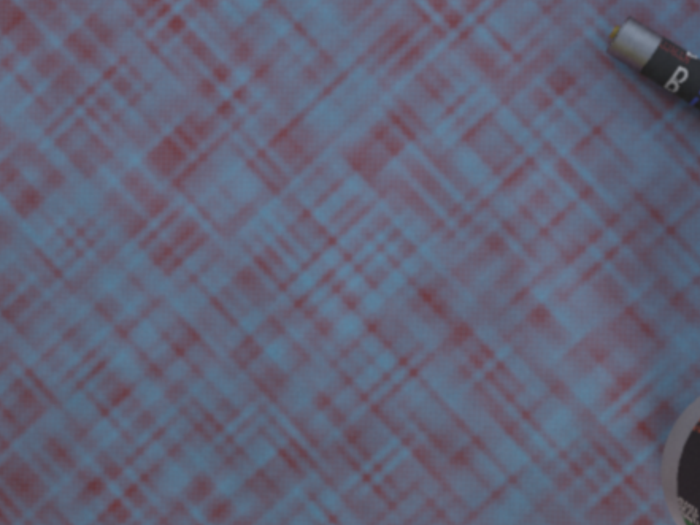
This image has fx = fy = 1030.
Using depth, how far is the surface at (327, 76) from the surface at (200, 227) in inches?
2 inches
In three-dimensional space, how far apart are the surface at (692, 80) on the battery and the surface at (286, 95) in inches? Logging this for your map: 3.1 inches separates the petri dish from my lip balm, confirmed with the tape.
4 inches
